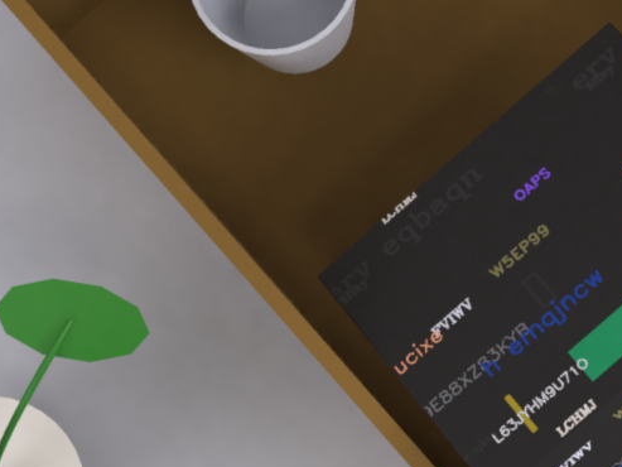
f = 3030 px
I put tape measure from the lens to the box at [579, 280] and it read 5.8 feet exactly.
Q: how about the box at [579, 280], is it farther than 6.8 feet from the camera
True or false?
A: False.
